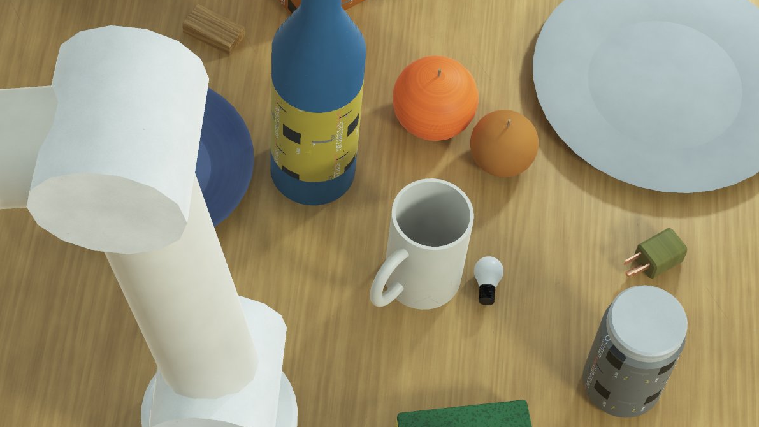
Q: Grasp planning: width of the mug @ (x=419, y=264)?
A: approximately 0.07 m
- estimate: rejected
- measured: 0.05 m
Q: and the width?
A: 0.05 m
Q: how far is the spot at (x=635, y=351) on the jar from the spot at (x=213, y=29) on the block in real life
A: approximately 0.39 m
